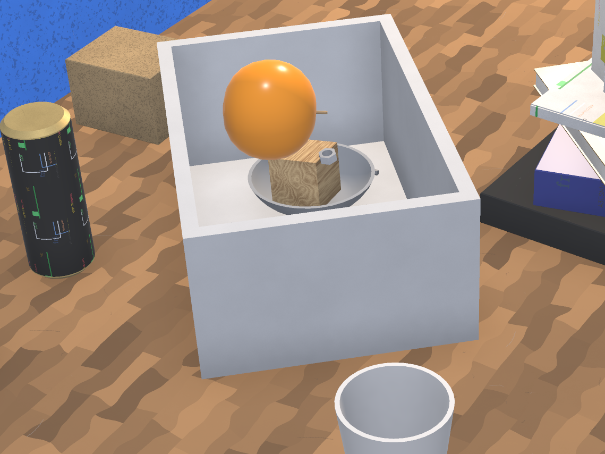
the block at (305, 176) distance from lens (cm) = 108.5
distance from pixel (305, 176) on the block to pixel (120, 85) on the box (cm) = 23
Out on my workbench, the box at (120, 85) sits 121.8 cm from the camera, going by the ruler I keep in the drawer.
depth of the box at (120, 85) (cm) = 121.8
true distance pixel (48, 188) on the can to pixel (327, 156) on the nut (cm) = 22
